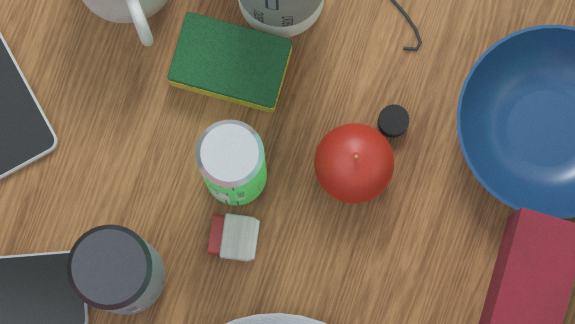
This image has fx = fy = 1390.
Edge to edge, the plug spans 4 cm.
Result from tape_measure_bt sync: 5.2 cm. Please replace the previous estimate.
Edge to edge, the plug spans 5.2 cm.
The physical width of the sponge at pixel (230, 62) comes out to 8.4 cm.
